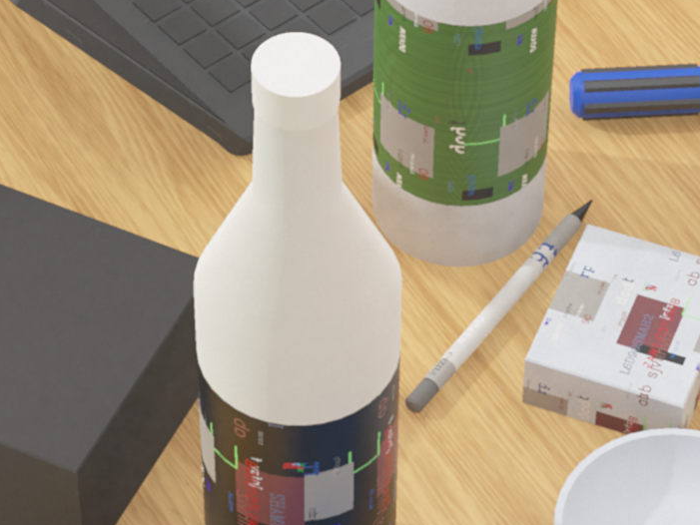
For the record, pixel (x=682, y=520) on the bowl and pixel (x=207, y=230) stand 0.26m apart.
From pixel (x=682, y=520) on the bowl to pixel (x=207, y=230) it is 0.26m.
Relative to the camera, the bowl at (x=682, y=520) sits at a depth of 1.46m.
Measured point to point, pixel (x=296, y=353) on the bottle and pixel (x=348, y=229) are 0.05m apart.
